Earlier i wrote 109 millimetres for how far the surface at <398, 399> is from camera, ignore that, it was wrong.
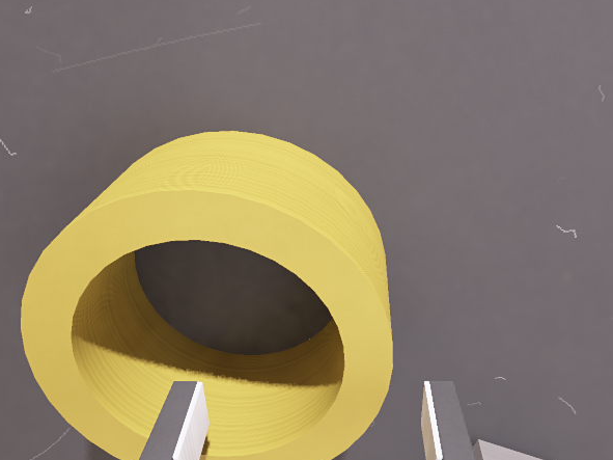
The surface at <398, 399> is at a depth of 223 millimetres.
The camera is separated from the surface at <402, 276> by 197 millimetres.
